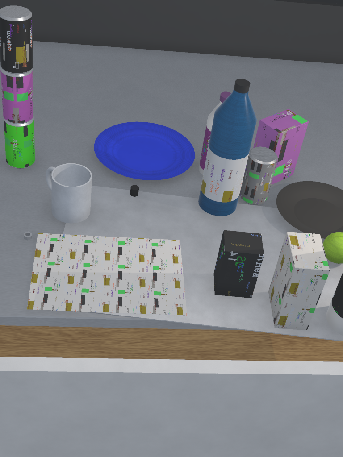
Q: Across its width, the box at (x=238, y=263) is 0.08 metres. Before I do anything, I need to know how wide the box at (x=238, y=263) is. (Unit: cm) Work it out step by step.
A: Real span = 8.0 cm (given)
Answer: 8.0 cm
